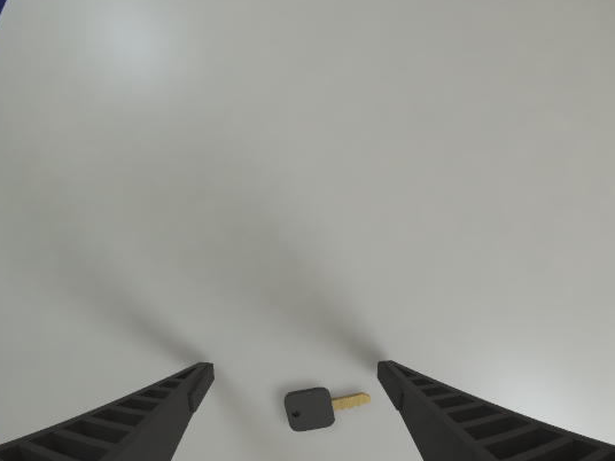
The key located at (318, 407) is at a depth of 14 cm.
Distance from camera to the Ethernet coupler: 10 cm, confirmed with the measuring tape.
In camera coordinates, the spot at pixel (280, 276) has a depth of 14 cm.
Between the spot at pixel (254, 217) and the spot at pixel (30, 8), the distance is 24 cm.
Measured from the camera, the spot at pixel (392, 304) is 14 cm away.
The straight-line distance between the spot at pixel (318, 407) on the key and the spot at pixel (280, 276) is 7 cm.
